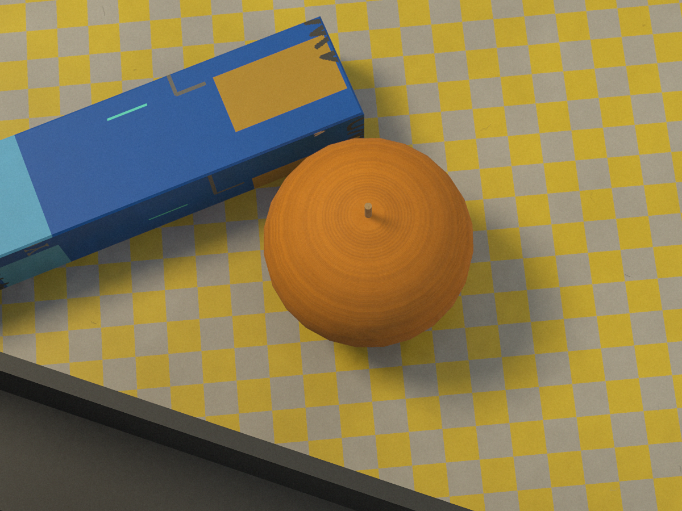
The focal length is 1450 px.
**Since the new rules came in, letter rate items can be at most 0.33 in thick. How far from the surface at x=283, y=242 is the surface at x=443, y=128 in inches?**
roughly 4.2 in

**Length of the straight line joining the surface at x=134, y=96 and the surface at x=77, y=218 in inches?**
roughly 2.1 in

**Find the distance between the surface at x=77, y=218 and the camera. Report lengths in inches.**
roughly 21.3 in

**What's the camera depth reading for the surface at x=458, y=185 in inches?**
roughly 22.8 in

